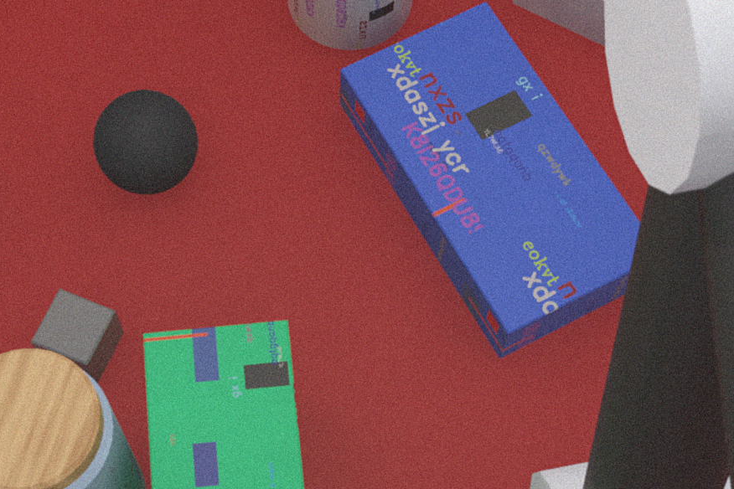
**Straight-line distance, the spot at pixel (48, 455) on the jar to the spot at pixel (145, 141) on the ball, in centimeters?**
Roughly 21.4 cm.

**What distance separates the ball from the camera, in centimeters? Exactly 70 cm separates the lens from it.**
70 cm.

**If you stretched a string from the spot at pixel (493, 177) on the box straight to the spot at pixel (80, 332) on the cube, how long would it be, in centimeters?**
Roughly 23.1 cm.

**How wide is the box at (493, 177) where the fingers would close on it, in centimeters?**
Roughly 9.9 cm.

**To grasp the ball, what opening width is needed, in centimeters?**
Roughly 5.5 cm.

